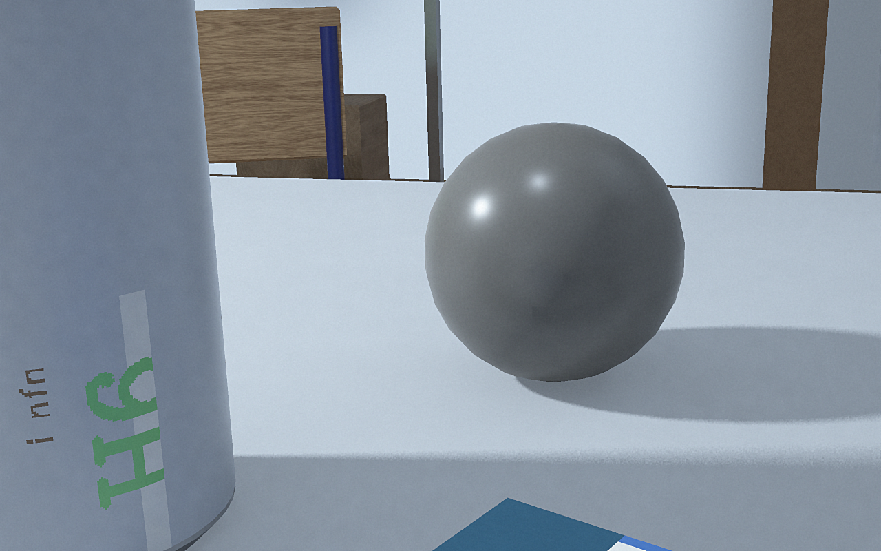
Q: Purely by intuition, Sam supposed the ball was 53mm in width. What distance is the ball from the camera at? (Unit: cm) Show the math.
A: True span: about 5.4 cm
Edge pixels: (425, 252), (684, 252)
Span in pixels = 684 - 425 = 259 px
Focal length: about 1090 px
Distance from the camera = focal length * true span / span in pixels = 1090 * 5.4 / 259 = 22.7 cm
